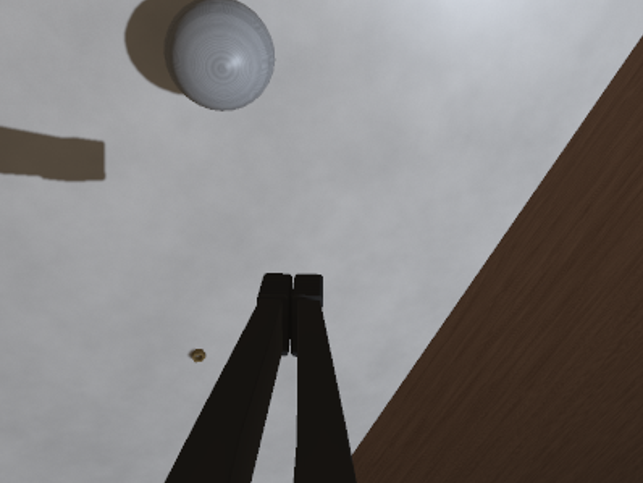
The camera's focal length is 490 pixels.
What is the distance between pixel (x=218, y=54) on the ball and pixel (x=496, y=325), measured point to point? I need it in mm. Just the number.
1474
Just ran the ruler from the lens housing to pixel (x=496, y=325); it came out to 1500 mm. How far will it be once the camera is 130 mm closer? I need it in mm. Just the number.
1370
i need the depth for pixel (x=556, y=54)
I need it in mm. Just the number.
319
